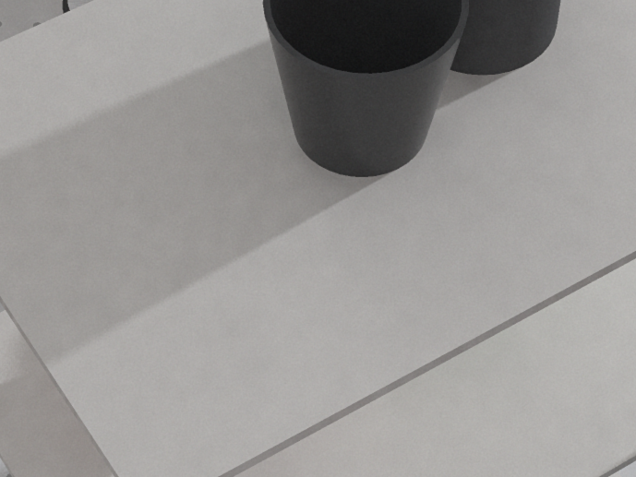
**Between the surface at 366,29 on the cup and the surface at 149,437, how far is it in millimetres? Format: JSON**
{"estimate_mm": 213}

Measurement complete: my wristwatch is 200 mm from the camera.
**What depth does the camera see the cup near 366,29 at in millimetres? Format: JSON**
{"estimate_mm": 903}

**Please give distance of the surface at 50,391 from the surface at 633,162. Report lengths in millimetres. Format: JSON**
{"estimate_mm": 340}

